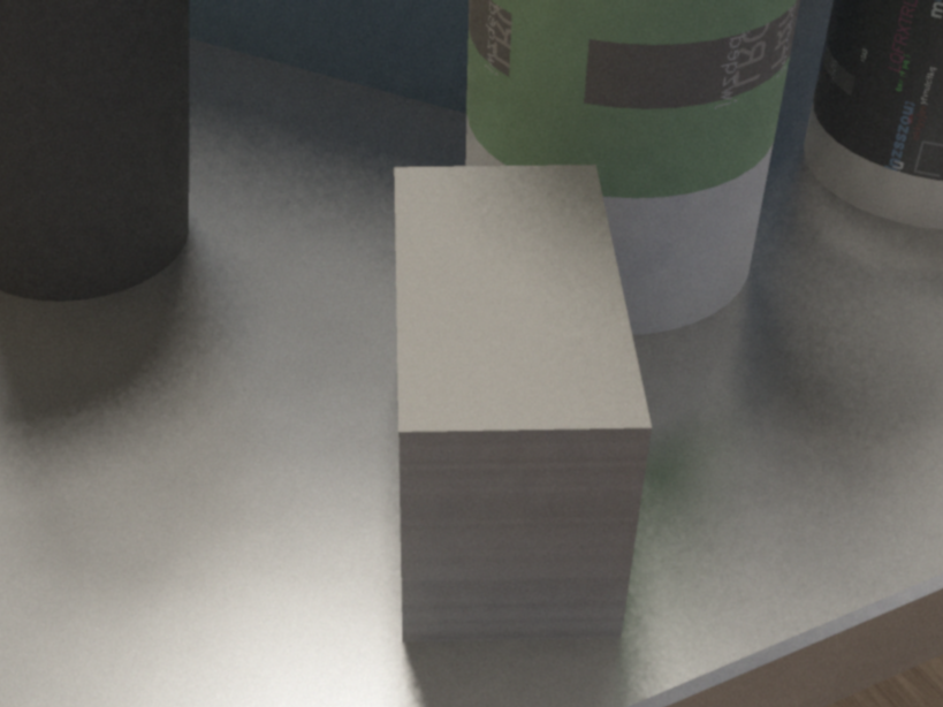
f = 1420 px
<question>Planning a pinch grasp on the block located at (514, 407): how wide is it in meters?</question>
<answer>0.043 meters</answer>
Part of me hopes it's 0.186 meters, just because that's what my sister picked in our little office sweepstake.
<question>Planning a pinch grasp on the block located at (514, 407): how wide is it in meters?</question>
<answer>0.043 meters</answer>
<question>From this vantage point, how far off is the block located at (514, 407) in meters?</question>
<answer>0.246 meters</answer>
